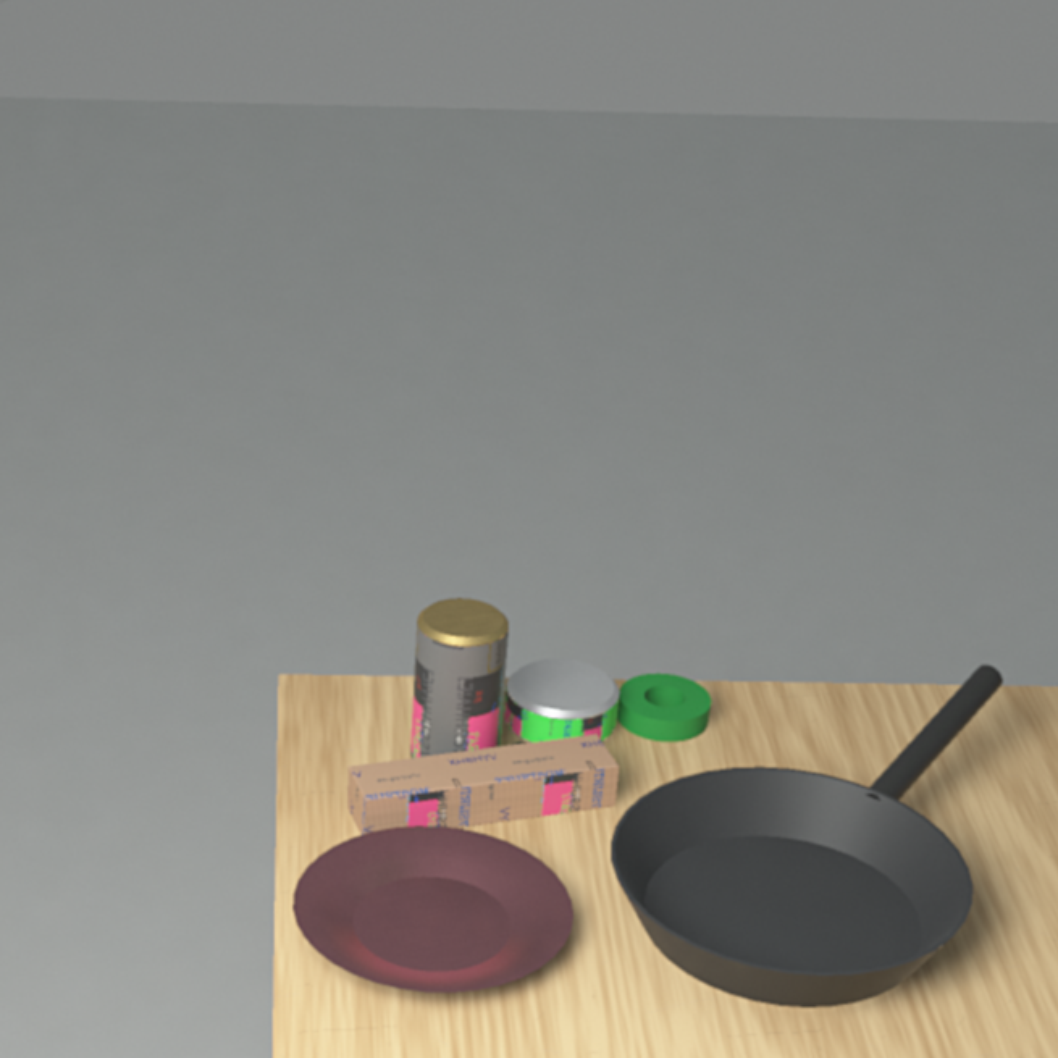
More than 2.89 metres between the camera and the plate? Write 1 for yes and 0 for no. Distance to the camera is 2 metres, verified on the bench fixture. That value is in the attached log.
0
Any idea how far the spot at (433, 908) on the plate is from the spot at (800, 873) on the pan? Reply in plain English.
It comes to 0.33 metres.
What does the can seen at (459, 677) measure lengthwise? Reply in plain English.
It's 0.14 metres long.
